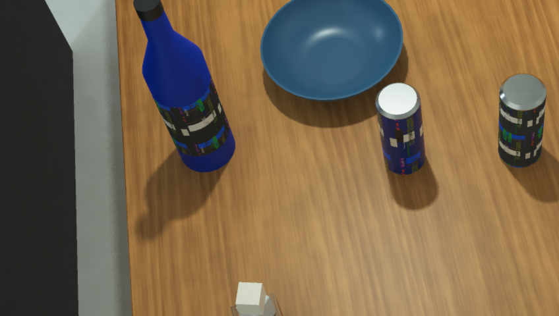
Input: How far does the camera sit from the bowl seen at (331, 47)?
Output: 142.9 cm
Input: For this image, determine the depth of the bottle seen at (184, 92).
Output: 121 cm
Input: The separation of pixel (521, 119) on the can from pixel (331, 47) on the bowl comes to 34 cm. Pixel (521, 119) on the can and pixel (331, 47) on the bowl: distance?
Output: 34 cm
